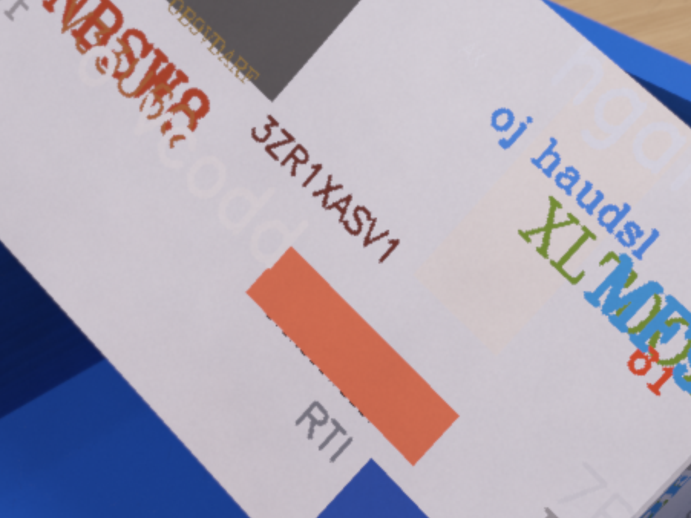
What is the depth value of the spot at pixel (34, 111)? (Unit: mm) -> 336 millimeters
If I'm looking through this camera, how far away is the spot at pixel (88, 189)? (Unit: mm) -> 329 millimeters
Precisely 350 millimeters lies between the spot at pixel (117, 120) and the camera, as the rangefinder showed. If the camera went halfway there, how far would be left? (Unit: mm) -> 175 millimeters
